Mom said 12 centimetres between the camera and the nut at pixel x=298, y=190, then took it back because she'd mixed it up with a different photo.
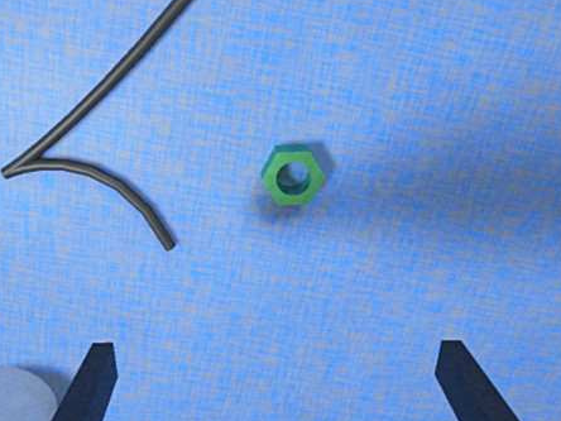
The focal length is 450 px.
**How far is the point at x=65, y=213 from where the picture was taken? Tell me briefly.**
About 22 centimetres.

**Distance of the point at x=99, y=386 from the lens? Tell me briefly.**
13 centimetres or so.

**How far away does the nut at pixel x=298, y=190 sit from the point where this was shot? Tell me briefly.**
Looks like 22 centimetres.

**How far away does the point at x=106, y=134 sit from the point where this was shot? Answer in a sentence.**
That's 21 centimetres.

